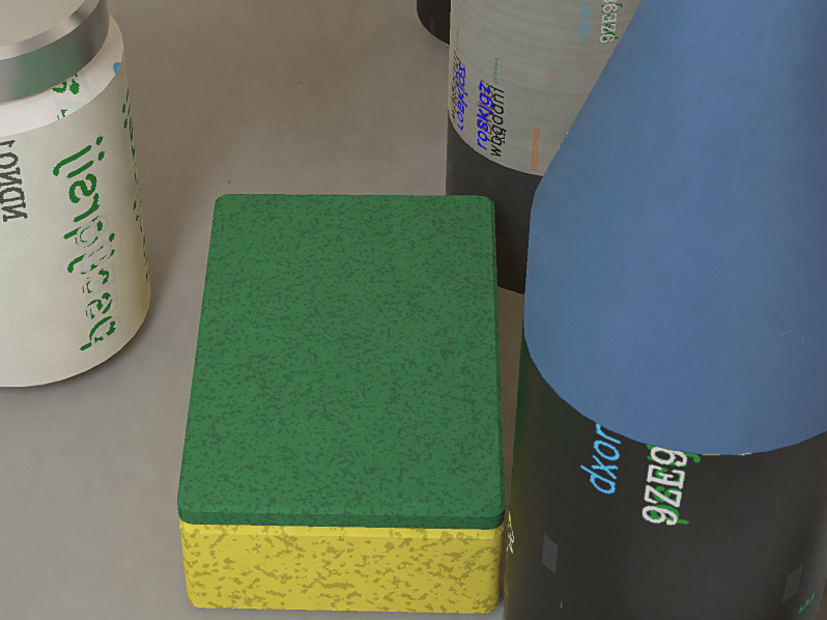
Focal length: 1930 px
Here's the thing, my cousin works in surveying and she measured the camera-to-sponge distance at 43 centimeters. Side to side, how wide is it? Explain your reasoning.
Distance: about 43.0 cm (from the question)
Edges: (190, 398), (500, 405)
Size in pixels = sqrt((500 - 190)^2 + (405 - 398)^2) = 310 px
Physical size = distance * size in pixels / focal length = 43.0 * 310 / 1930 = 6.9 cm
